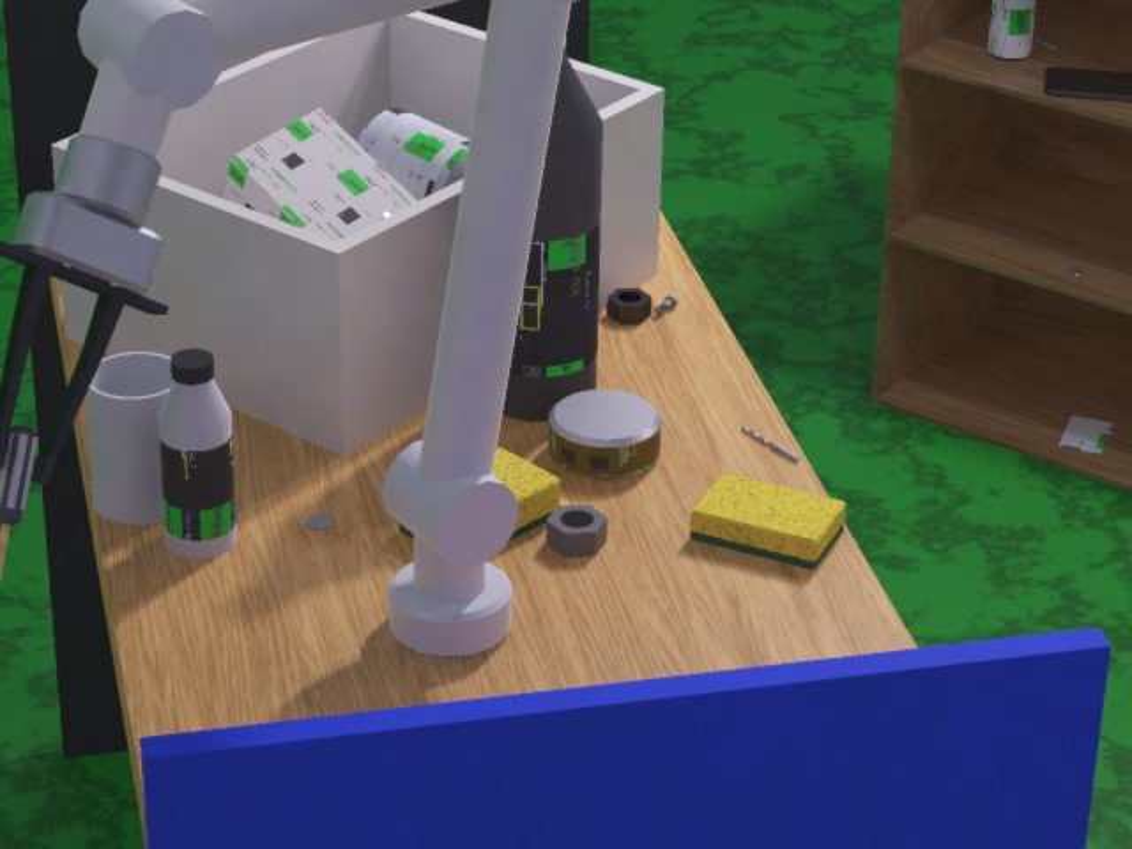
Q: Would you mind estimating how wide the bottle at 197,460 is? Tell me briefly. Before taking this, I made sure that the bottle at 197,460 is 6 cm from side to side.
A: The bottle at 197,460 measures 6 cm across.
